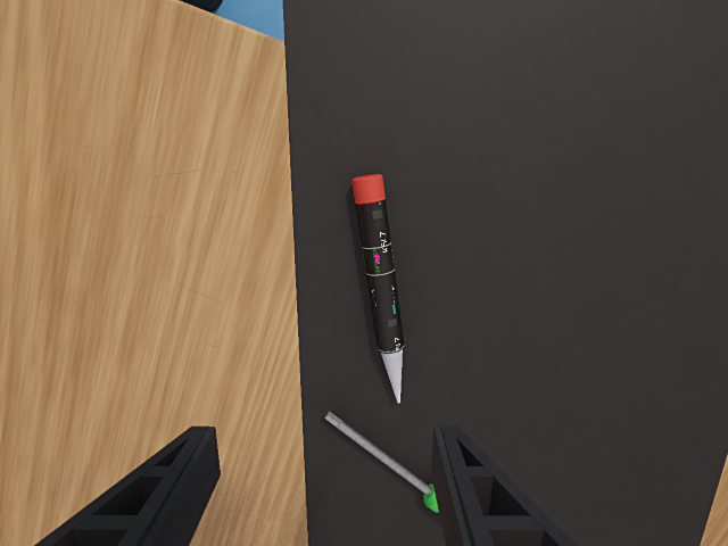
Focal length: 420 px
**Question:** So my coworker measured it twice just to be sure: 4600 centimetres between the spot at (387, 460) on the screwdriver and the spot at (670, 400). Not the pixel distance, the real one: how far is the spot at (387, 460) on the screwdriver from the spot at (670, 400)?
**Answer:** I think there's been a mix-up: it looks like 17.3 centimetres, not 4600 centimetres.

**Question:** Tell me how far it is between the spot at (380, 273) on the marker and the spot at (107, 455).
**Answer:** Roughly 20.4 centimetres in a straight line.

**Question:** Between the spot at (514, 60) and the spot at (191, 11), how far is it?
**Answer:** About 14.9 centimetres, straight-line.

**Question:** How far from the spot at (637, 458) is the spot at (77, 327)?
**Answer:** Close to 34.2 centimetres.

